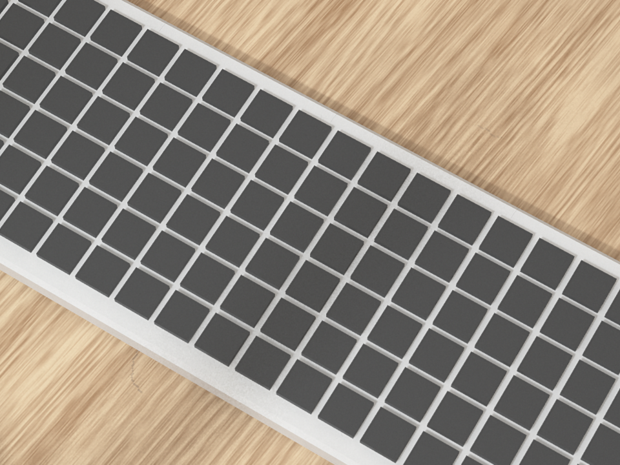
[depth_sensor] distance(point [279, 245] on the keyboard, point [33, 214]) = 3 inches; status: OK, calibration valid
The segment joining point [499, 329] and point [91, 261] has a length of 5 inches.
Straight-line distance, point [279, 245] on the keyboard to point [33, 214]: 3 inches.
